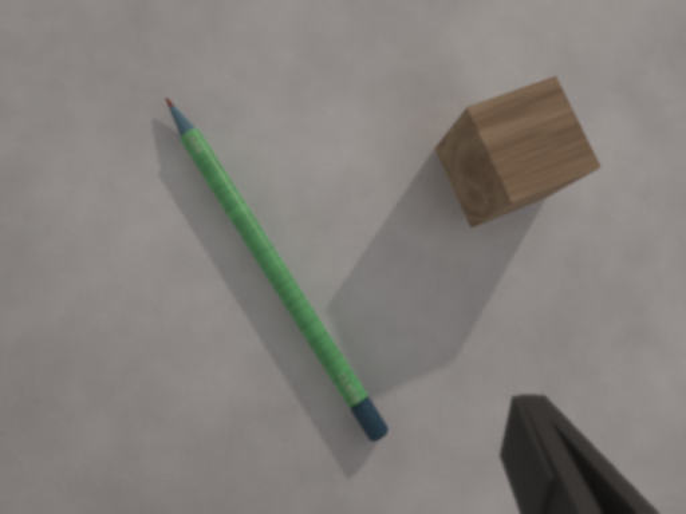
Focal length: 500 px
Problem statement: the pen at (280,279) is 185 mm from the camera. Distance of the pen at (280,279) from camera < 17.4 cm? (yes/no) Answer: No
